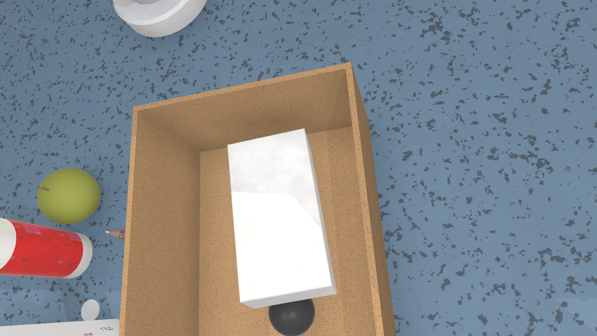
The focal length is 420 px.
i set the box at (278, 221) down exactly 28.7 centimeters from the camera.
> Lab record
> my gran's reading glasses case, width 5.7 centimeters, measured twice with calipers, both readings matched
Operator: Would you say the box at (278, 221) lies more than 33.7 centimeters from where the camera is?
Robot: no
